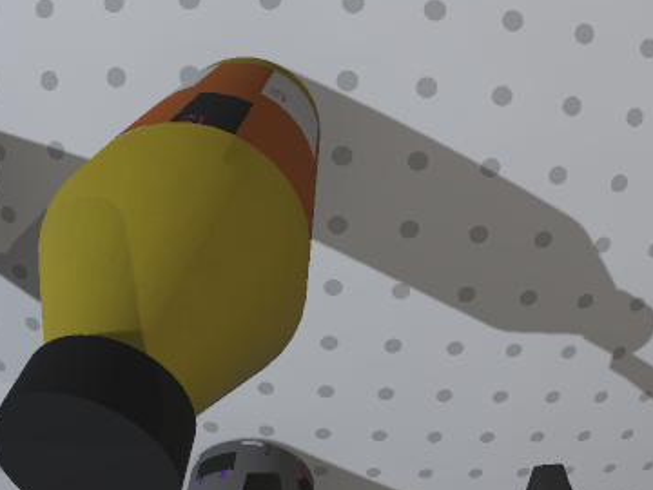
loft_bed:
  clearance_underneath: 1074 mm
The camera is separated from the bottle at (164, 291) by 90 mm.
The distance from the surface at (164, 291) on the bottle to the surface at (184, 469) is 29 mm.
